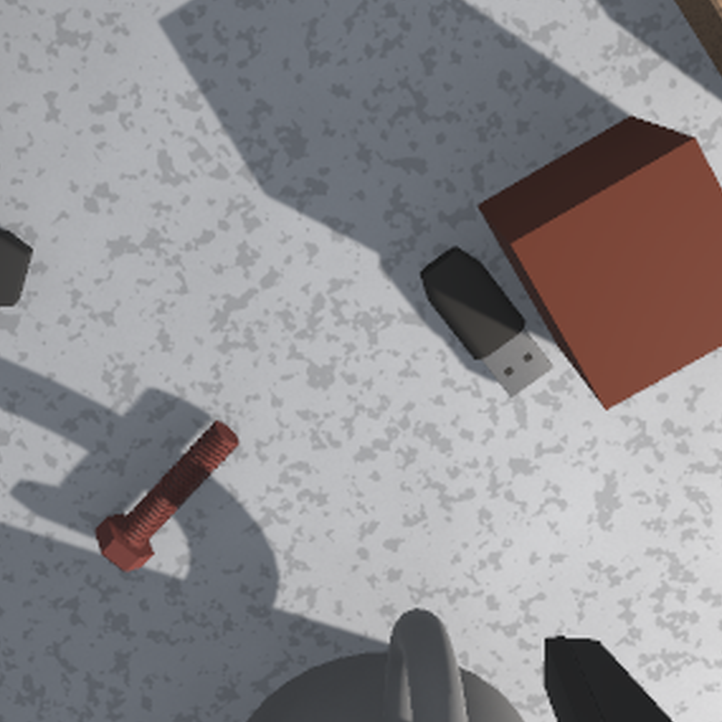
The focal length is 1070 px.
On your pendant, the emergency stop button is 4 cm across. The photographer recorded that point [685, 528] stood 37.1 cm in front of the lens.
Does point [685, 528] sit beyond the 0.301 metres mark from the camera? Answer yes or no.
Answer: Yes.
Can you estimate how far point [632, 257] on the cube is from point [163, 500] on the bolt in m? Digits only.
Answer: 0.162
